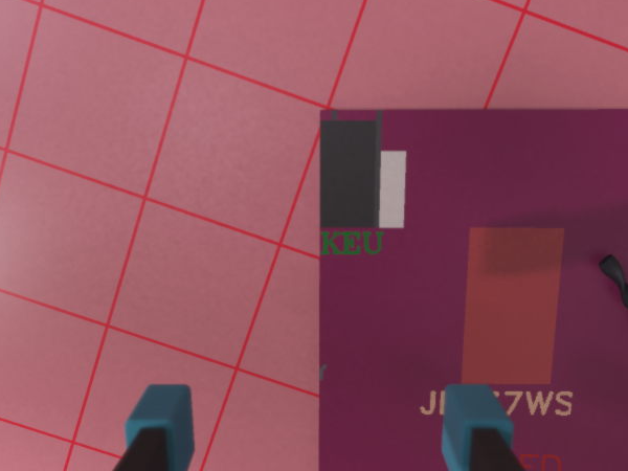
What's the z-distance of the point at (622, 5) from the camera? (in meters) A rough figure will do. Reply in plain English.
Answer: The depth of the point at (622, 5) is 0.19 m.
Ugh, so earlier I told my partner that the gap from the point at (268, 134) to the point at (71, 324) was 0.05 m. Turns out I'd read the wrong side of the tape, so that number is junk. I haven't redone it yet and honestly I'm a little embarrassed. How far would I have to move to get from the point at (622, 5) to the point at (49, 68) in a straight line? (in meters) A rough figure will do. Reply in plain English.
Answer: The Euclidean distance from the point at (622, 5) to the point at (49, 68) measures 0.2 m.
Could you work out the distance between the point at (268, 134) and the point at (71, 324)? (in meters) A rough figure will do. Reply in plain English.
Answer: Straight-line distance, the point at (268, 134) to the point at (71, 324): 0.11 m.
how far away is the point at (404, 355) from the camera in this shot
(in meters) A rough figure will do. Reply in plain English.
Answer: The z-distance from the camera to the point at (404, 355) is 0.21 m.
